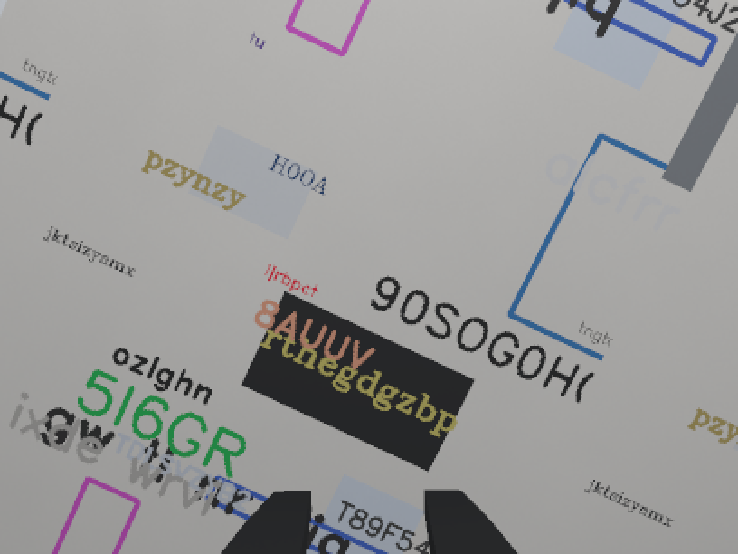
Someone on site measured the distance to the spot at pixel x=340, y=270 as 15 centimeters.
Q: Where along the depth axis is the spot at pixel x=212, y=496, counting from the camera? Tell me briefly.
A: The camera sees the spot at pixel x=212, y=496 at a depth of 16 centimeters.
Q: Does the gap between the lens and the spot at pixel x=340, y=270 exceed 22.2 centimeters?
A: no
